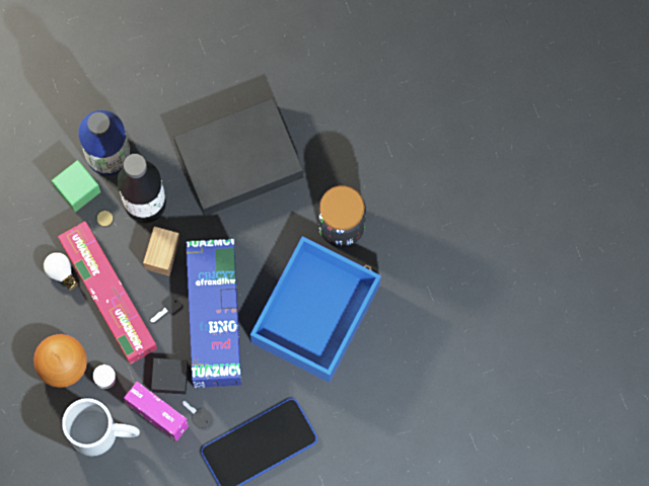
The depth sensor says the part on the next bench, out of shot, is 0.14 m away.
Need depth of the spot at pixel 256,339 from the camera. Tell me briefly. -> 3.91 m, roughly.
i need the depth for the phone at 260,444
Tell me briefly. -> It's roughly 3.92 m from the lens.
